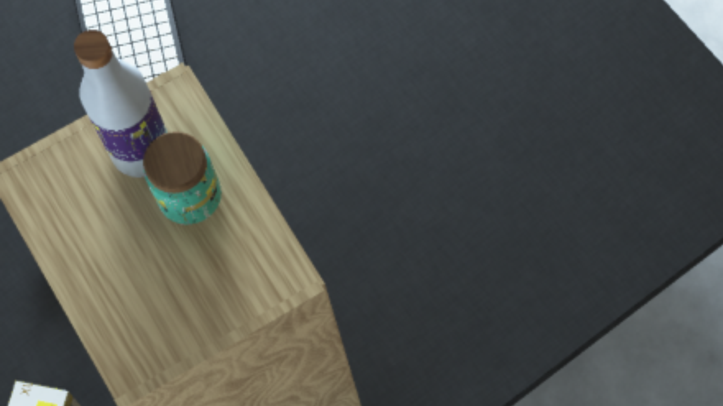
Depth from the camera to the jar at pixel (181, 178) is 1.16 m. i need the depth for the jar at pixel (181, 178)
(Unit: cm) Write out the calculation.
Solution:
Depth ≈ 116.0 cm, as given
No estimate is needed, so the answer is 116.0 cm.
